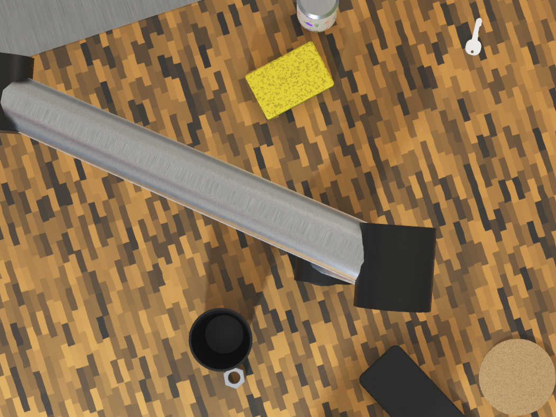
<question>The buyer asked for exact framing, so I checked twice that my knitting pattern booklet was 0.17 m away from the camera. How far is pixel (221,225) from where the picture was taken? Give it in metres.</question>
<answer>1.88</answer>
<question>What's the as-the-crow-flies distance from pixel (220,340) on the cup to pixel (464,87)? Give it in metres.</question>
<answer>0.47</answer>
